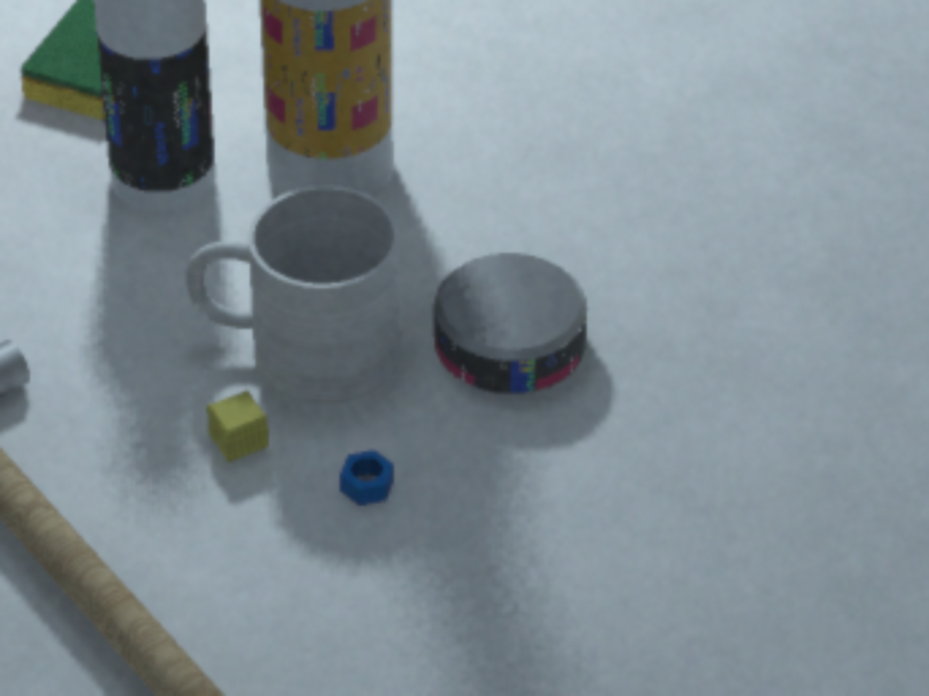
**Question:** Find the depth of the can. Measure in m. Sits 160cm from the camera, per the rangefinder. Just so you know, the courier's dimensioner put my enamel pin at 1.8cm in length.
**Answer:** 1.6 m

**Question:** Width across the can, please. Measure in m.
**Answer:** 0.08 m

